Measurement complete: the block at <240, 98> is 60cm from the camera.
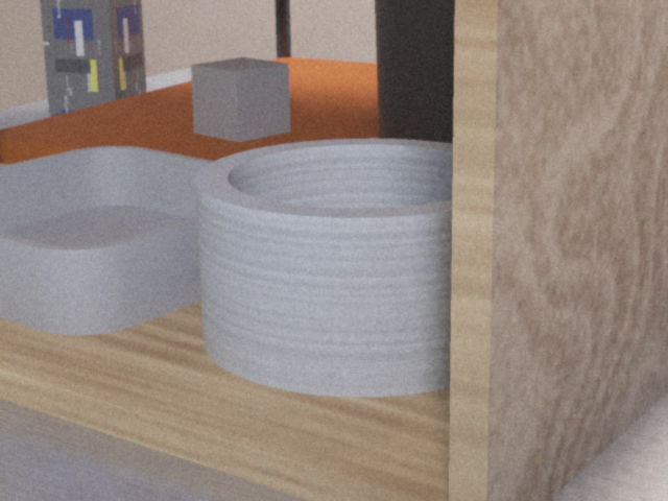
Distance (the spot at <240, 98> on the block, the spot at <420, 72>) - 10.9cm
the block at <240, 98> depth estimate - 60cm
